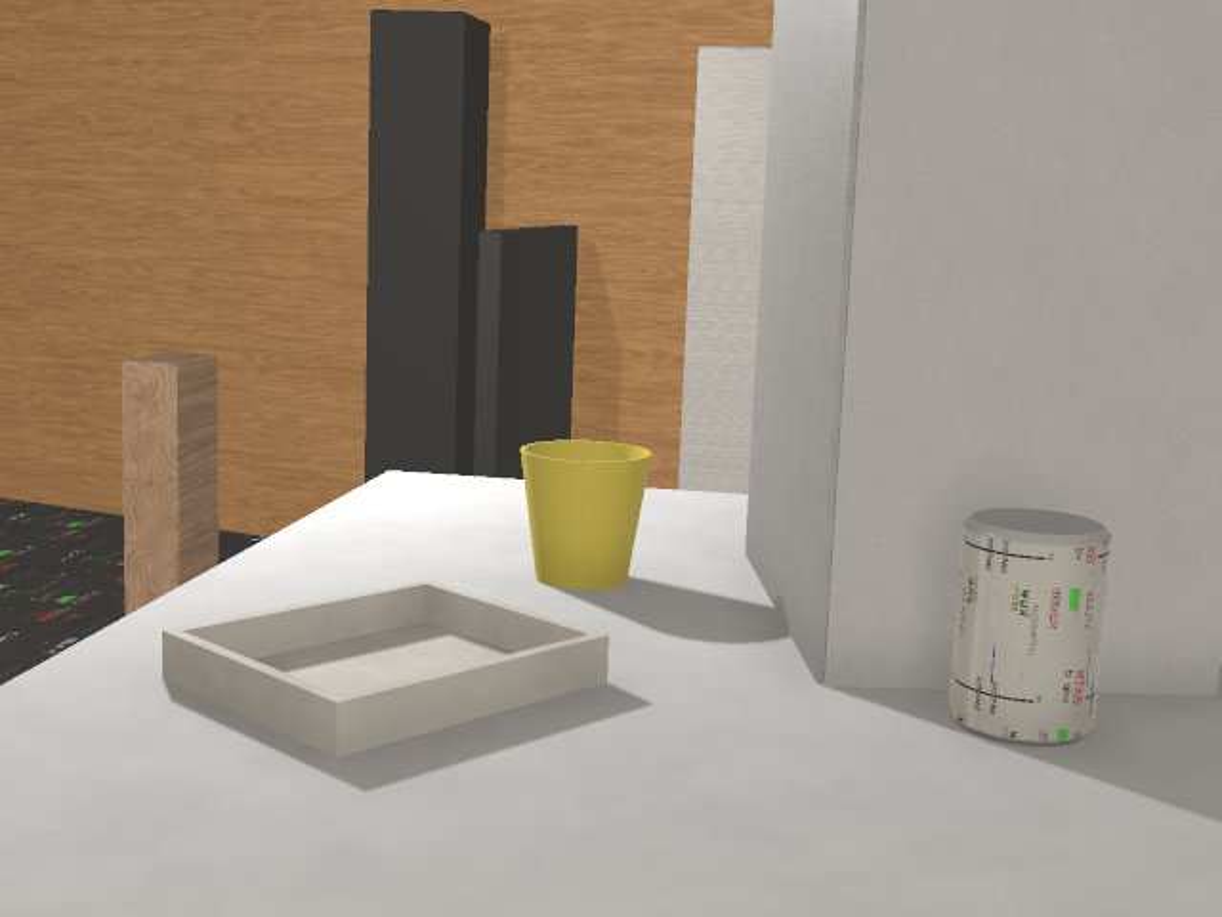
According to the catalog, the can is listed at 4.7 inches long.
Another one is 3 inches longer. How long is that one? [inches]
7.7 inches
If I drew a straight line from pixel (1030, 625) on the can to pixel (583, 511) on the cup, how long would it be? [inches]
about 14.1 inches
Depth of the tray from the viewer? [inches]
about 35.4 inches
